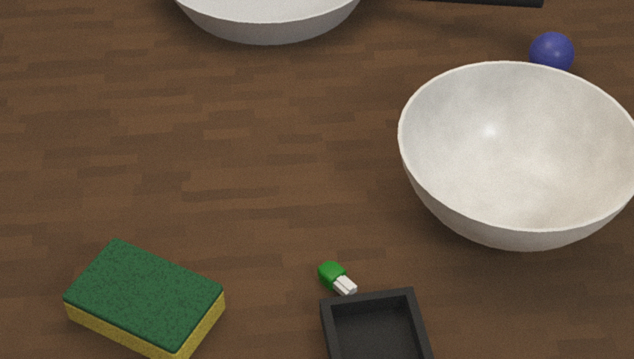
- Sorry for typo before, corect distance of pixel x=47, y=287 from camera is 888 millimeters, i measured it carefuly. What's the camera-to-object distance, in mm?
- 888 millimeters
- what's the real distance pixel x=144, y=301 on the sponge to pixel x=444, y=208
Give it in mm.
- 284 millimeters
